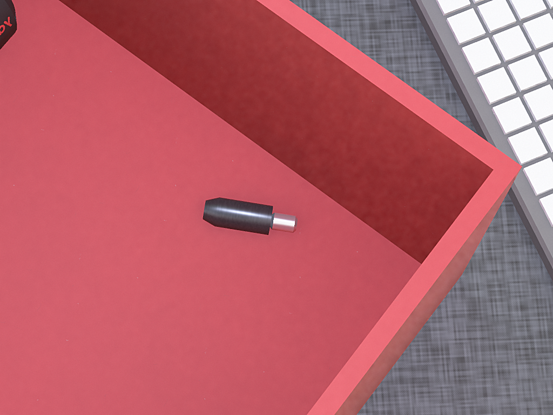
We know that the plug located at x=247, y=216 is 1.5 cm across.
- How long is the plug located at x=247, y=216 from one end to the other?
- 4.9 cm.
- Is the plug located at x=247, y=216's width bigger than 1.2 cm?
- Yes.
